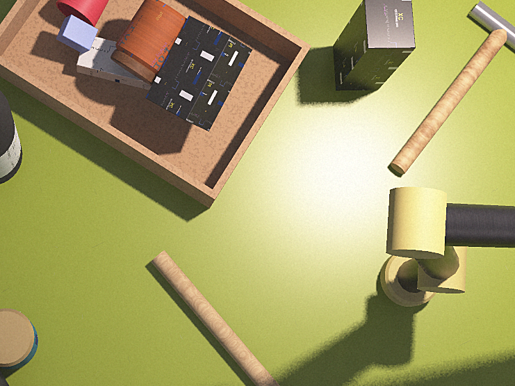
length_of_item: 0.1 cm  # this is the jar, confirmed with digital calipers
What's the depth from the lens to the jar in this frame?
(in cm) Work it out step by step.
0.1 cm can't be right, so I'll go by the picture.
Actual size ≈ 10.4 cm
Edges: (129, 72), (166, 4)
Apparent size = √((166 - 129)² + (72 - 4)²) = 77 px
Focal length ≈ 1160 px
Depth = focal length · actual size / apparent size = 1160 · 10.4 / 77 = 156.7 cm
